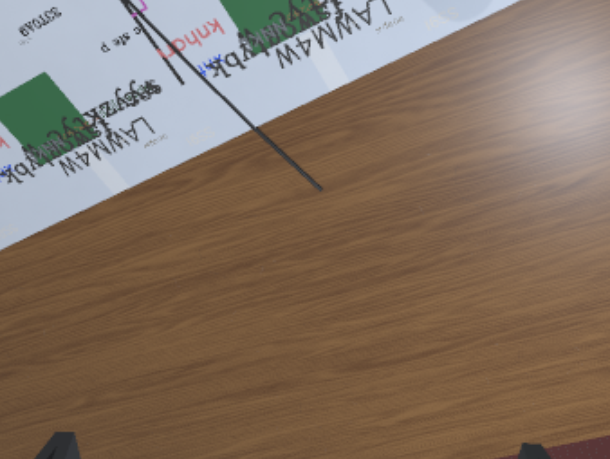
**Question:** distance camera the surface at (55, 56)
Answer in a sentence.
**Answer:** Its depth is about 46 cm.

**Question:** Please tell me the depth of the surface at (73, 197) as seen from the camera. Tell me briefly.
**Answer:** 53 cm.

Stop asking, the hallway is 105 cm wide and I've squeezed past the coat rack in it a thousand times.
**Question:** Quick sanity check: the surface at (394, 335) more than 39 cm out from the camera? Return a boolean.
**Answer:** True

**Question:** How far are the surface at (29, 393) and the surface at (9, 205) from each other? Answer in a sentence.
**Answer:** I get 21 cm.

